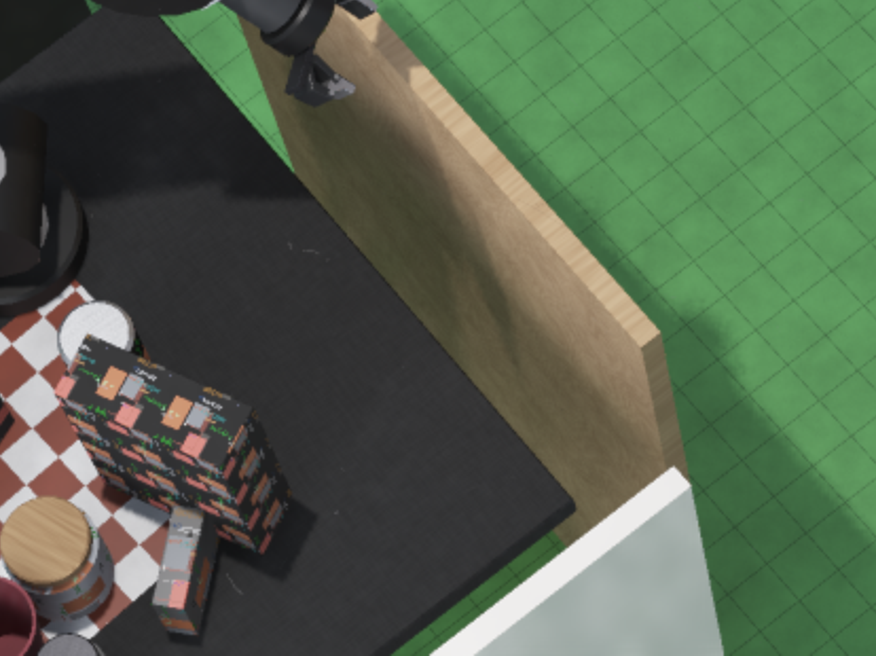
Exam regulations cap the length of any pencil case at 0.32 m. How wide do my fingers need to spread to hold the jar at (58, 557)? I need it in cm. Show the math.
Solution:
Distance ≈ 351.2 cm
Opposite edges: (19, 583), (96, 531)
Size in the image = √((96 − 19)² + (583 − 531)²) = 93 px
Focal length ≈ 4270 px
Physical size = distance × size in the image ÷ focal length = 351.2 × 93 ÷ 4270 = 7.6 cm
